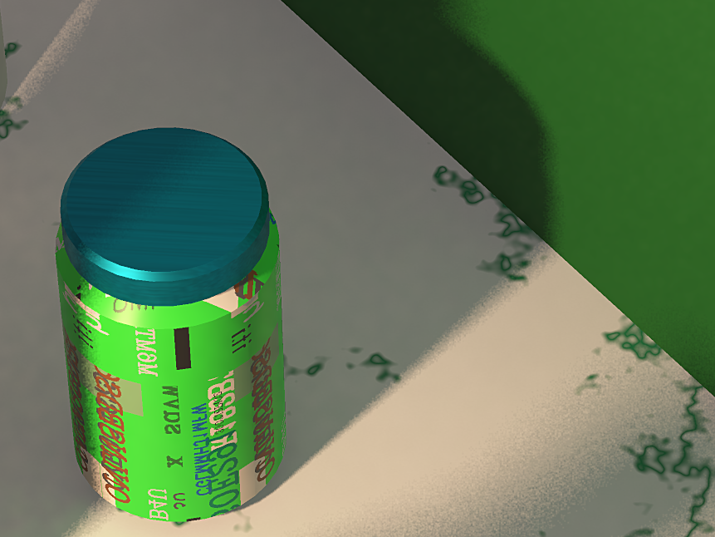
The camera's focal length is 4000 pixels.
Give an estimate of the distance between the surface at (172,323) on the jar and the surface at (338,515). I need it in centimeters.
Approximately 11 cm.

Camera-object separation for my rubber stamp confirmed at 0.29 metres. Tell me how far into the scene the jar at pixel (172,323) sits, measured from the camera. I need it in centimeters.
Approximately 117.1 cm.

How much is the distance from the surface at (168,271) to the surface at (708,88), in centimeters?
Approximately 17 cm.

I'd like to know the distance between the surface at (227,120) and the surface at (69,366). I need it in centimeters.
Approximately 16.9 cm.

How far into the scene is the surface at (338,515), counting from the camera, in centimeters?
Approximately 124.8 cm.

